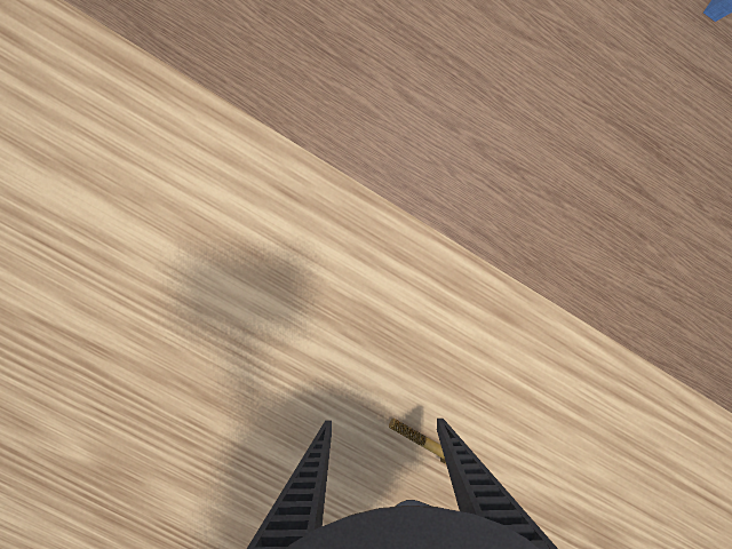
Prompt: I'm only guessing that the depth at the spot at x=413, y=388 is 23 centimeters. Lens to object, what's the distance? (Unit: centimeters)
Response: About 18.4 centimeters

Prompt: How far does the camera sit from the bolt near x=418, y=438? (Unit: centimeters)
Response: About 18.1 centimeters

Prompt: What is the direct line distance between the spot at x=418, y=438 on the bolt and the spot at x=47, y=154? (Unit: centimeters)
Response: About 23.6 centimeters

